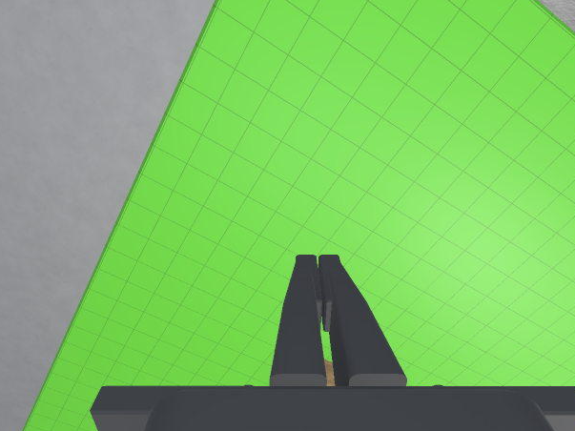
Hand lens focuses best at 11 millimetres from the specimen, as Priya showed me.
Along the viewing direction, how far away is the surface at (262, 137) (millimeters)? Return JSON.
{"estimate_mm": 203}

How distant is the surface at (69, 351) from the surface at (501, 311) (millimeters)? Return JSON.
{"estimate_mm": 326}

